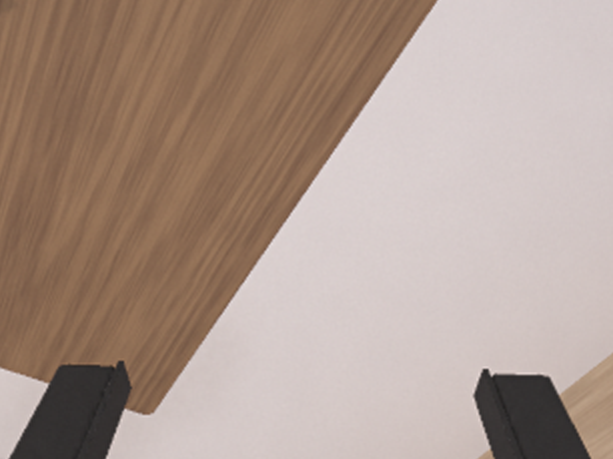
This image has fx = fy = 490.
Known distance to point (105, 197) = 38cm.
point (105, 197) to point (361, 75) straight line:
21.2cm
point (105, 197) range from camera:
38cm
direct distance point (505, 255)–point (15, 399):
51.5cm
